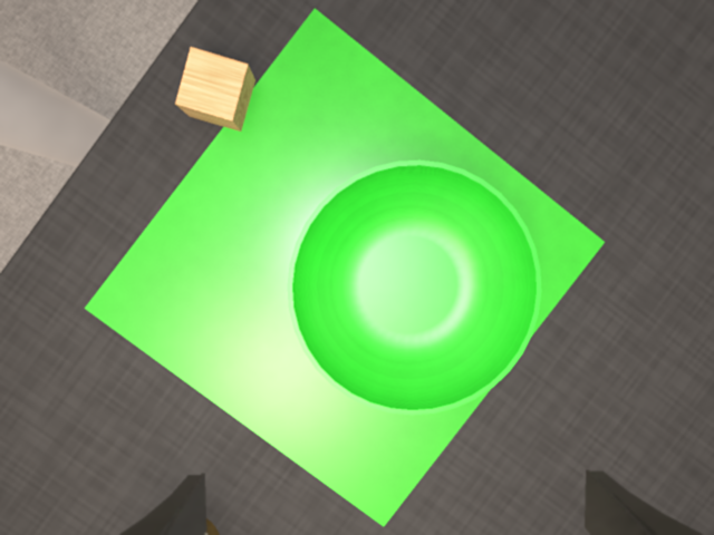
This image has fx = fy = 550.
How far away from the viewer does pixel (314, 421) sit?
14.9 inches
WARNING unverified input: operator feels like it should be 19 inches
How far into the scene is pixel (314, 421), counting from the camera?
14.9 inches
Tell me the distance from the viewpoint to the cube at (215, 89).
13 inches
